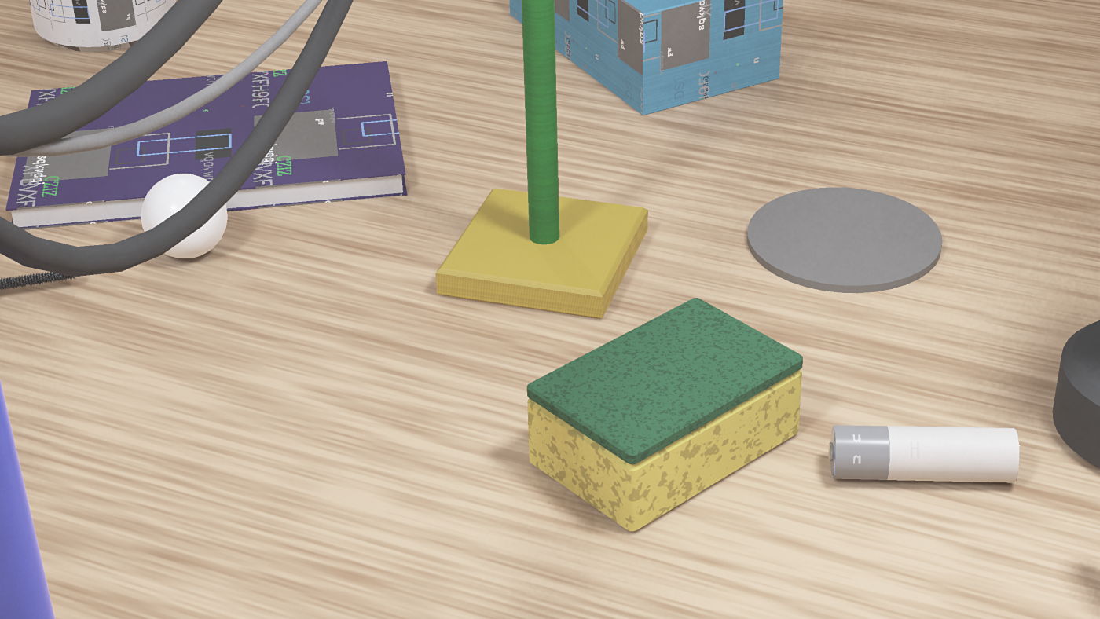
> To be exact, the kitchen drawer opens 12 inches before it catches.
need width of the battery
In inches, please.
0.8 inches
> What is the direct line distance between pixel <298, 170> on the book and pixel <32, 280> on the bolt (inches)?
5.7 inches
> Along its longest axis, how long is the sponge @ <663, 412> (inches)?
4.1 inches
